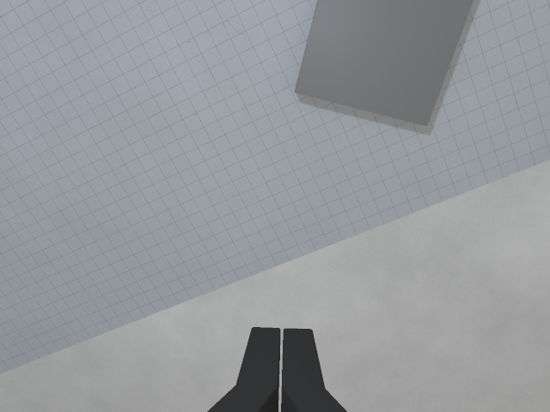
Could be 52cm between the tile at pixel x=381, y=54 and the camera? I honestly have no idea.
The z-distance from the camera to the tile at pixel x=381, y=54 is 23cm.
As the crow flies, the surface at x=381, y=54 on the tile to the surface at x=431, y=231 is 10cm.
